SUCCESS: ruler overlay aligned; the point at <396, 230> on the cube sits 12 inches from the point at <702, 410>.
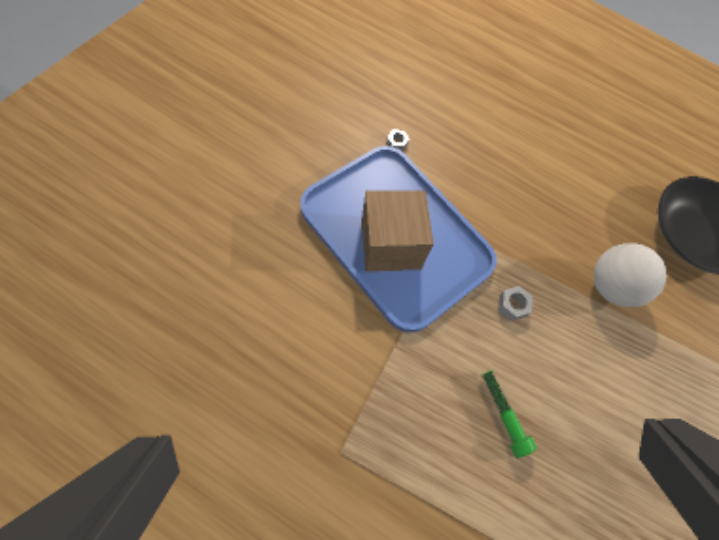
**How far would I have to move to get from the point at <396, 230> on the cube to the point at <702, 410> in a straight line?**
12 inches

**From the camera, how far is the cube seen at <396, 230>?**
13.8 inches

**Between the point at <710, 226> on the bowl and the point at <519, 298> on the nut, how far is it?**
9.2 inches

